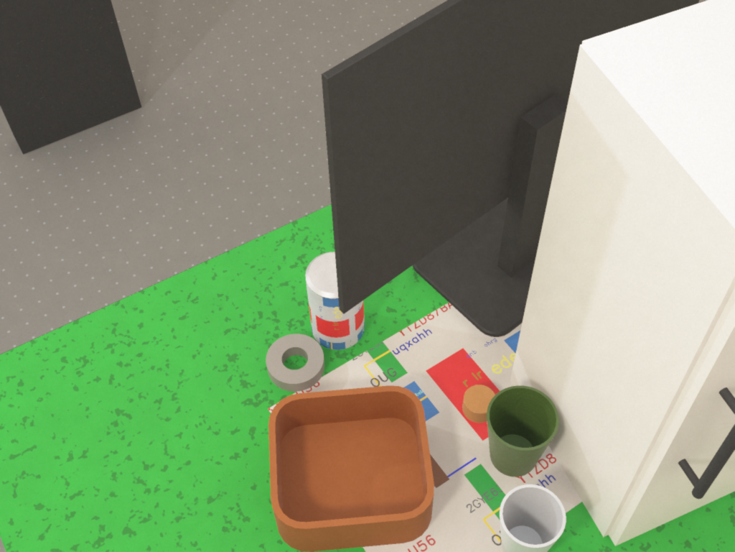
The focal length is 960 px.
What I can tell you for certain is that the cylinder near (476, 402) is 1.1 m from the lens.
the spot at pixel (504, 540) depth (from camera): 0.978 m.
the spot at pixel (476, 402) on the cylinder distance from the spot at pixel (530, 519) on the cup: 0.146 m.
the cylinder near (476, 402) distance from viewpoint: 1.1 m.
